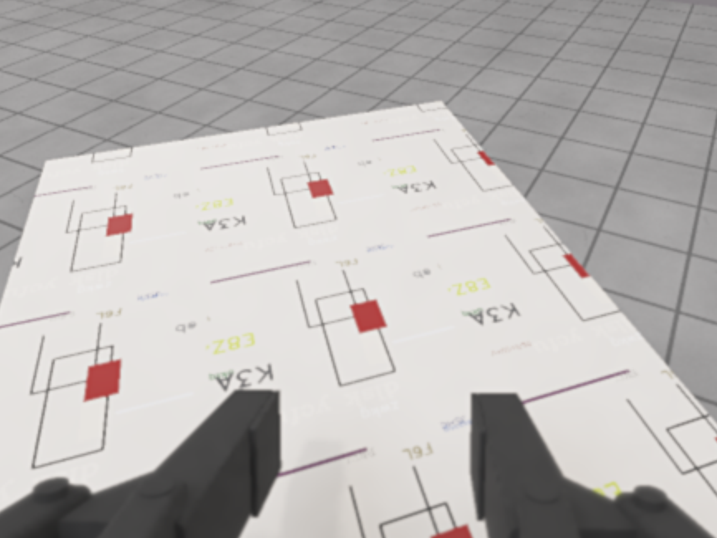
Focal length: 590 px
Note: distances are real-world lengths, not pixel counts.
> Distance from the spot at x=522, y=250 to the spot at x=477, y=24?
~277 millimetres
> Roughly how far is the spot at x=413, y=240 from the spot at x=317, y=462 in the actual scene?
~102 millimetres
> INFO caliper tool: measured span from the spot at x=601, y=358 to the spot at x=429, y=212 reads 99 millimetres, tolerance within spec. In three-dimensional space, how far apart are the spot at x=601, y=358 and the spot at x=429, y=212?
99 millimetres
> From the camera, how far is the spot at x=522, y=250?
~232 millimetres
